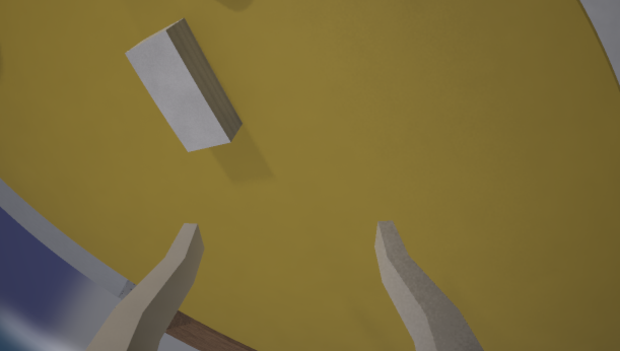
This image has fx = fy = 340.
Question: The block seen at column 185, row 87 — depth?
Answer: ~14.5 centimetres

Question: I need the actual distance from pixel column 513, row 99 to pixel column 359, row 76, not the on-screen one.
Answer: ~7 centimetres

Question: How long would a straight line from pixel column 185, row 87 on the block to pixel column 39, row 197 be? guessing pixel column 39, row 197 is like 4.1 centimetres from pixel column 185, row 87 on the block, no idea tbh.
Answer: ~32.1 centimetres

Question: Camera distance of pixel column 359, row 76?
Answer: ~14.1 centimetres

